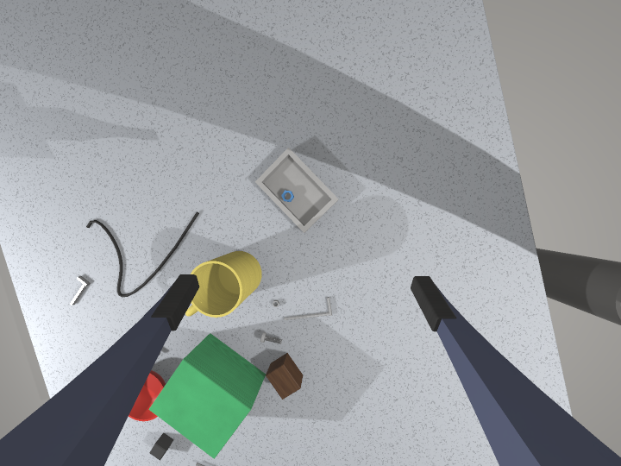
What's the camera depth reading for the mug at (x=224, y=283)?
40 cm
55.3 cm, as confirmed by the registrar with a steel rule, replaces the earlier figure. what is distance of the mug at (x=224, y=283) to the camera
55.3 cm
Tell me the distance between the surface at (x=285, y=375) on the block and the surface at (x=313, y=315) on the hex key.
13.2 cm
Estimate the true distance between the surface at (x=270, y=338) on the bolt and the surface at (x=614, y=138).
222.5 cm
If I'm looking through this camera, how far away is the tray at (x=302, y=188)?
52.4 cm
